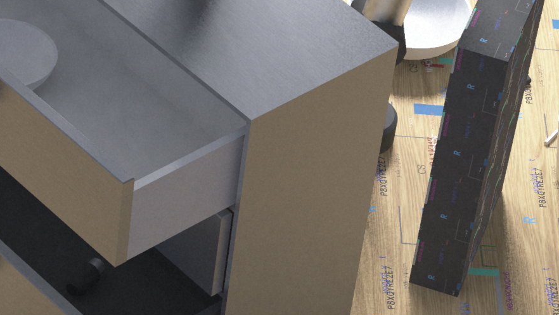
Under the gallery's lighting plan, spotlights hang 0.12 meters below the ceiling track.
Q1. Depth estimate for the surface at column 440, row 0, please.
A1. Along the camera's viewing axis, the surface at column 440, row 0 is 3 meters out.

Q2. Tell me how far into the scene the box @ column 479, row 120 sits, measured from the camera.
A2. The z-distance from the camera to the box @ column 479, row 120 is 2.5 meters.

